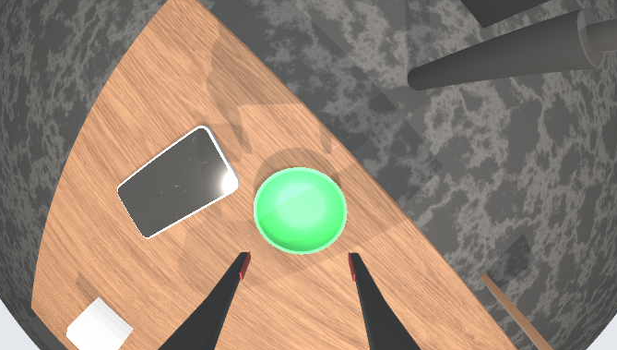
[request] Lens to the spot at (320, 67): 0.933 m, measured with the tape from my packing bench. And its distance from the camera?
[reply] 0.933 m, going by the figure you gave.
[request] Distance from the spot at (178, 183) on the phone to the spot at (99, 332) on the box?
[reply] 0.306 m
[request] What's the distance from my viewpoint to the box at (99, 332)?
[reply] The camera is 0.269 m from the box at (99, 332).
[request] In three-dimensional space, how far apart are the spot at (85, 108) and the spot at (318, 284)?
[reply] 1.428 m
